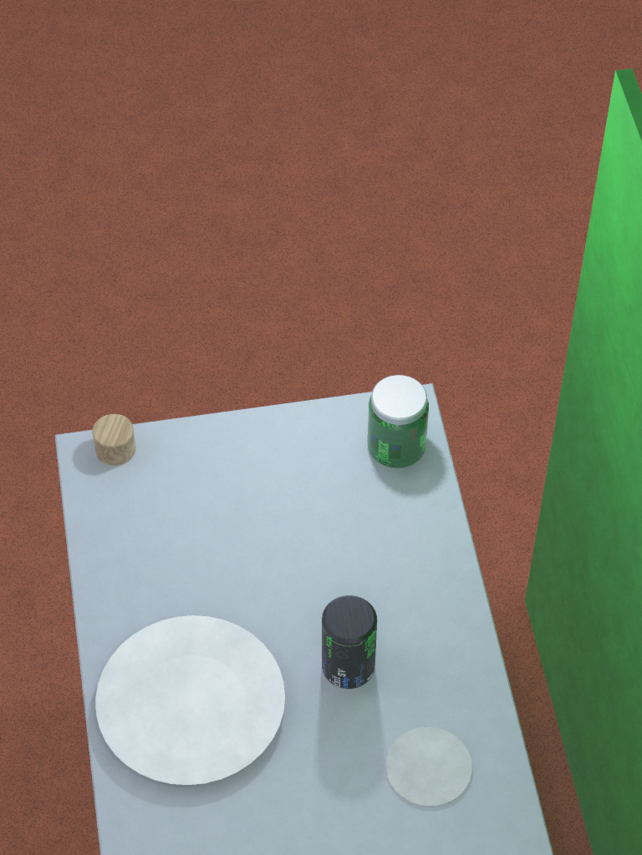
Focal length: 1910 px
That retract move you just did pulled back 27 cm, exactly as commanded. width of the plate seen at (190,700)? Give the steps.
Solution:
Depth ~ 232.1 cm
Opposite edges: (95, 700), (284, 700)
Size in the image = 284 - 95 = 189 px
Physical size = depth * size in the image / focal length = 232.1 * 189 / 1910 = 23.0 cm
